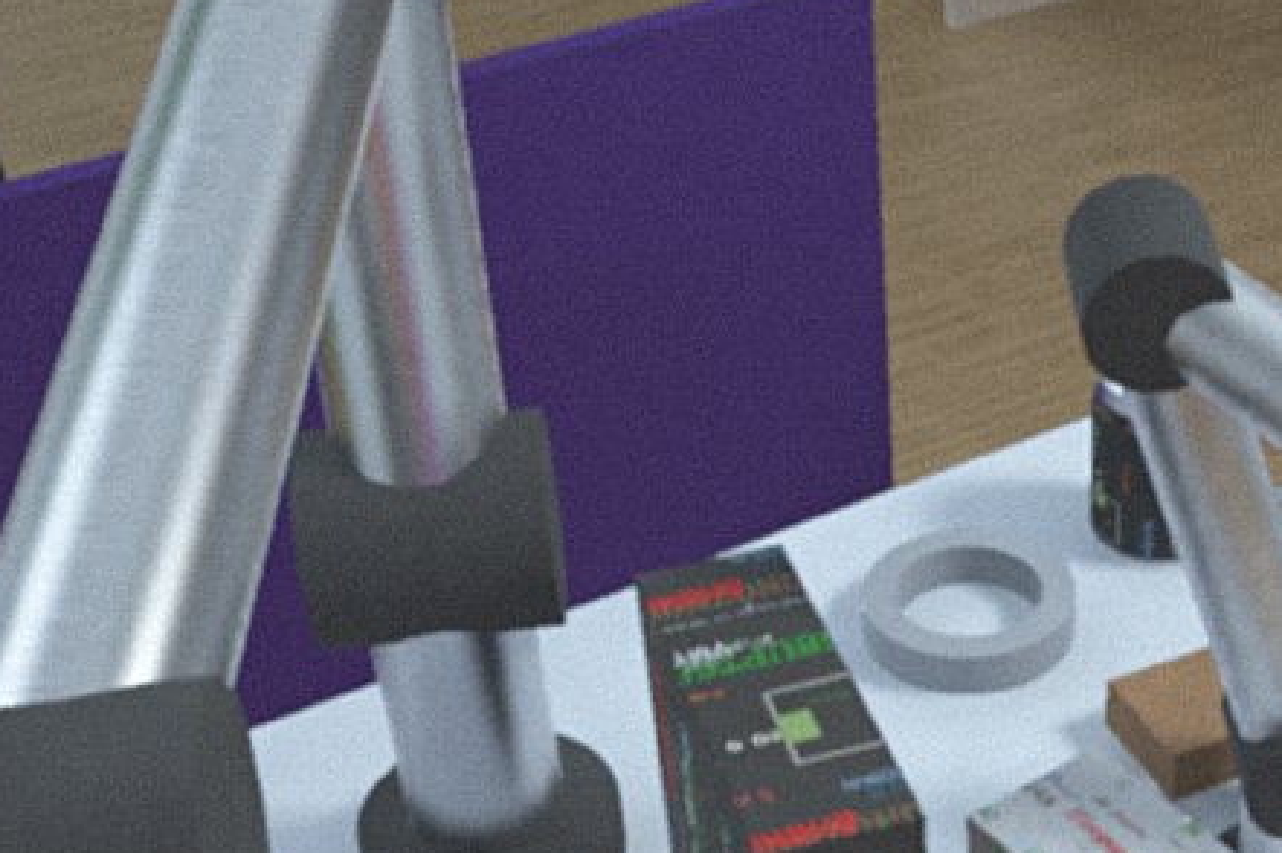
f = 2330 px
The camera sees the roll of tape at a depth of 1147mm.
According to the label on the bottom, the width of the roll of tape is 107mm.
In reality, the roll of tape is 107mm wide.
